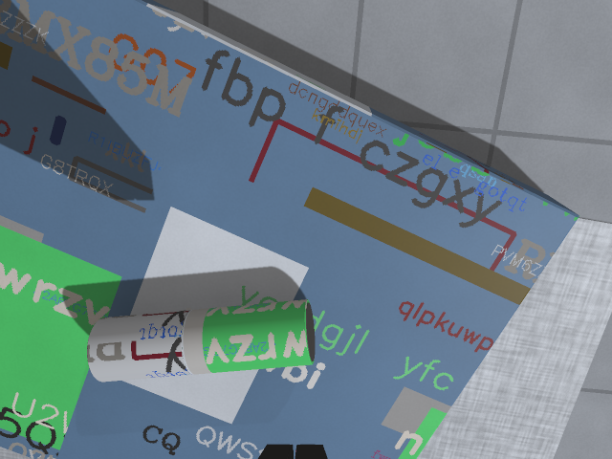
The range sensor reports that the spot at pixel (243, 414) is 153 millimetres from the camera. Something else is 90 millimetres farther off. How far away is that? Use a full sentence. Going by the figure you gave, it's 243 millimetres.
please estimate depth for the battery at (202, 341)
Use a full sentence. The distance between the lens and the battery at (202, 341) is 126 millimetres.
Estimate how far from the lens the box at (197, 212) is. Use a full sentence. The camera is separated from the box at (197, 212) by 133 millimetres.
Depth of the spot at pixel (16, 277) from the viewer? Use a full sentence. The depth of the spot at pixel (16, 277) is 144 millimetres.
